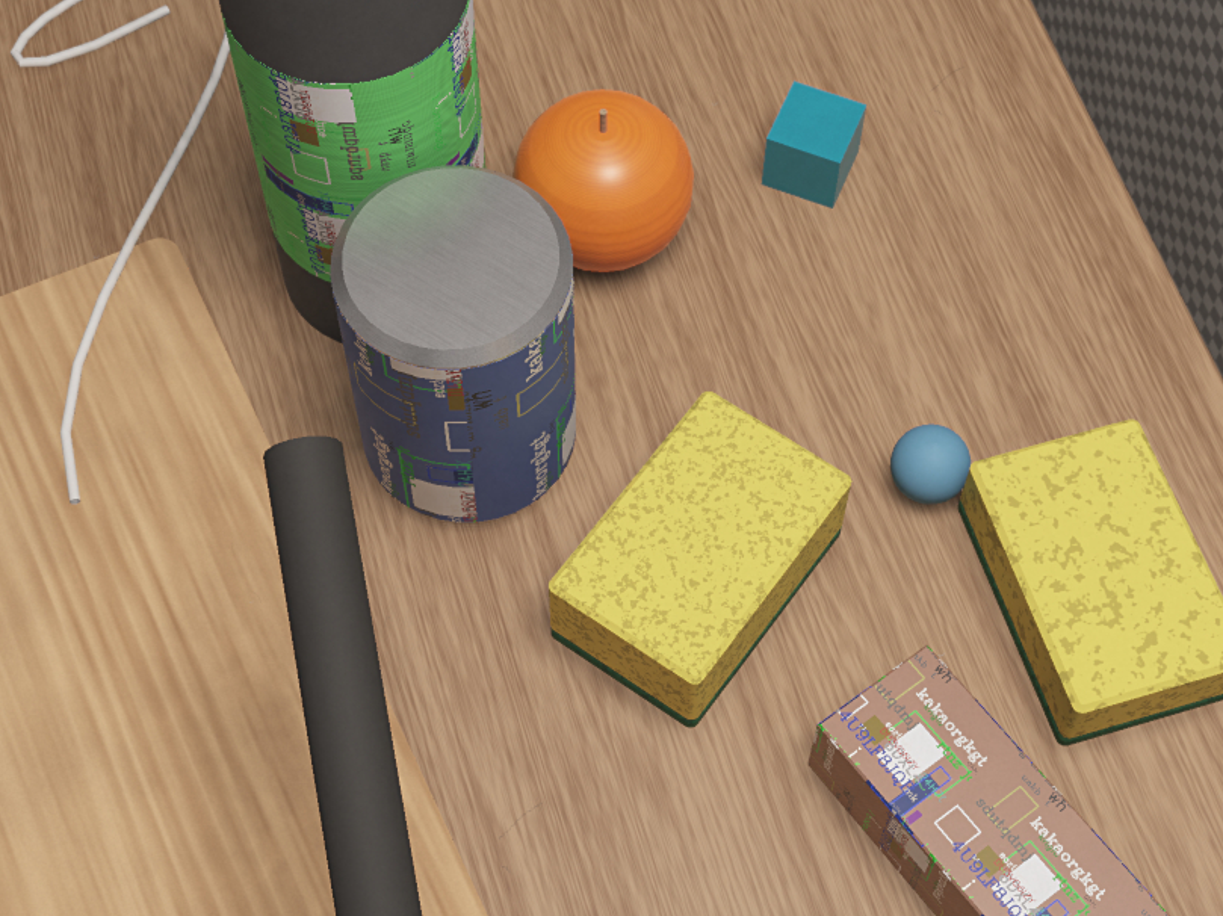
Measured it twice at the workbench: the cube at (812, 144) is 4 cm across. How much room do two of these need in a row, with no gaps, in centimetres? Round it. That comes to 8 cm.
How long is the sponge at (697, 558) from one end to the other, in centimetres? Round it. 12 cm.
